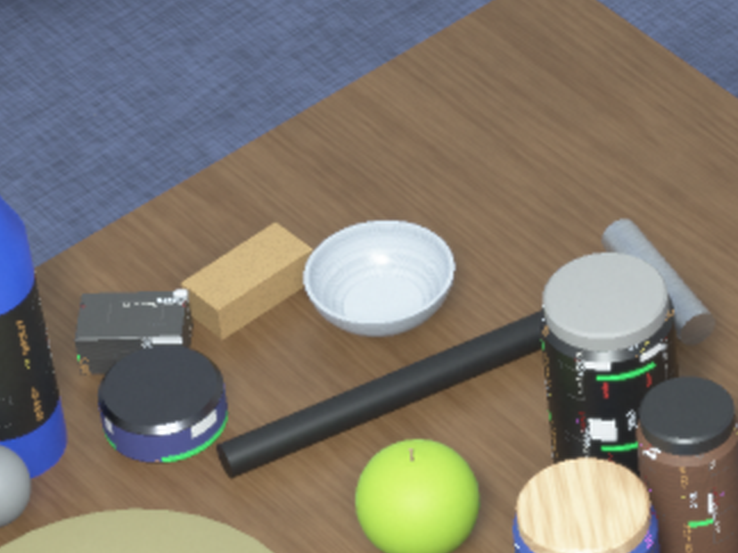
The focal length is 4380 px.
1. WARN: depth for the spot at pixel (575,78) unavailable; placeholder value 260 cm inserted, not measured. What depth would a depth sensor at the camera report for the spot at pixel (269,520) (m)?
Approximately 2.86 m.
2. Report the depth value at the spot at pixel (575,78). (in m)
Approximately 3.15 m.
